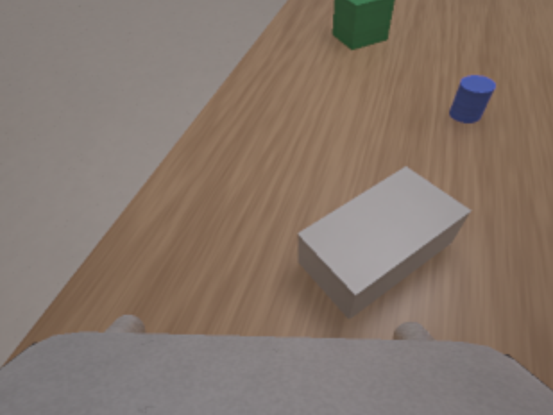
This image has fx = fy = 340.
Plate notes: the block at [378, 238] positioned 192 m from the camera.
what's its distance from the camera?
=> About 192 millimetres, going by the photo. Is 192 m a typo?
